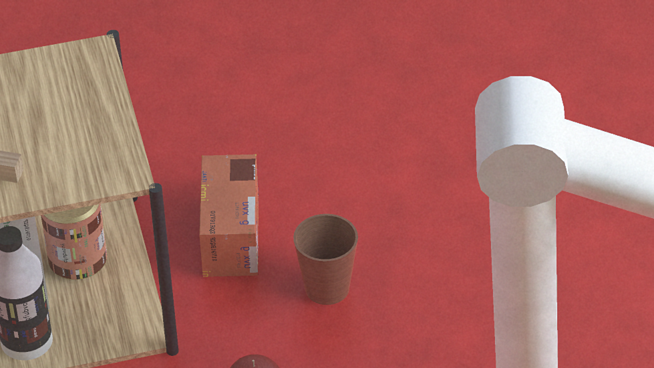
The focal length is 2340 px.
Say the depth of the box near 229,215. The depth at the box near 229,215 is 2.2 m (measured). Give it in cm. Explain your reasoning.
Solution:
Depth ≈ 220.0 cm (as stated)
So the depth is 220.0 cm.
